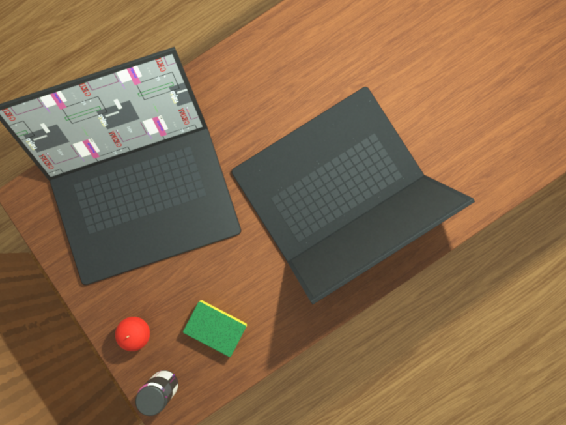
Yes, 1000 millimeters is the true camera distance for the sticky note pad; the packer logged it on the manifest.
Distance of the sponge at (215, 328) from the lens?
1250 millimeters

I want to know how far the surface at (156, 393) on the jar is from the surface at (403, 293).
1076 millimeters

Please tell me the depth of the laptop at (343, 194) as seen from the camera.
1282 millimeters

